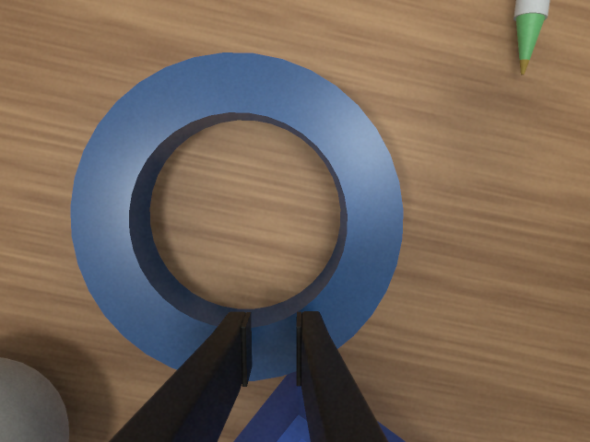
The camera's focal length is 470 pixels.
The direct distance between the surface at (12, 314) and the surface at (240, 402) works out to 9.8 centimetres.
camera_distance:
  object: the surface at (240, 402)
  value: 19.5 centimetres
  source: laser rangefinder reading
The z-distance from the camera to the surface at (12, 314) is 19.1 centimetres.
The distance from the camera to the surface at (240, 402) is 19.5 centimetres.
